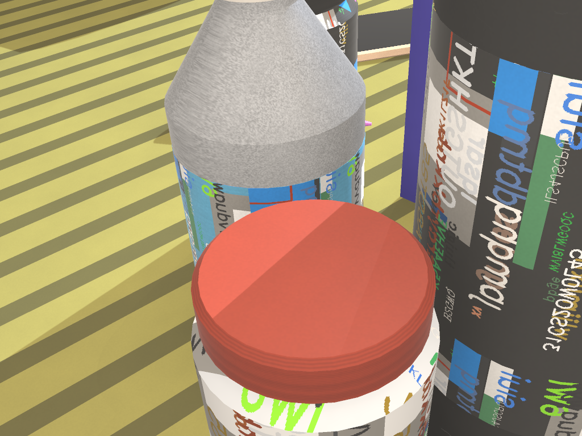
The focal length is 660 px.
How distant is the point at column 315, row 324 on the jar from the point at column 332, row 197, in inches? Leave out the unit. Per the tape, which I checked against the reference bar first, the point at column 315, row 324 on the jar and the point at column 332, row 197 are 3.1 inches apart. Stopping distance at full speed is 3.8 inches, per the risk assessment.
3.1

